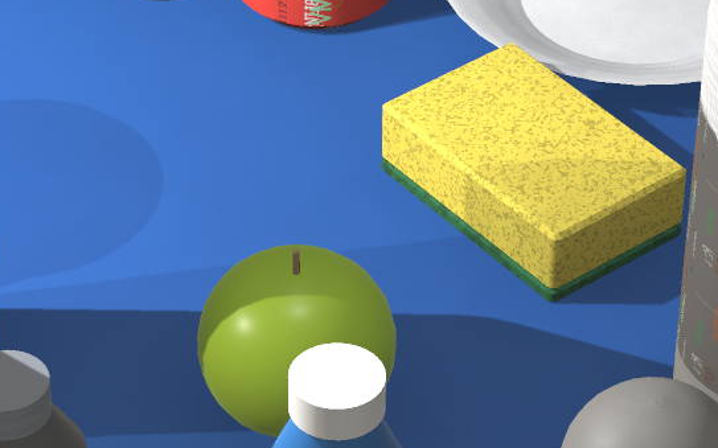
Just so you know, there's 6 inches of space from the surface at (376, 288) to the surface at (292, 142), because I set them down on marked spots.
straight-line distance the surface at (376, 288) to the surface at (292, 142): 6 inches
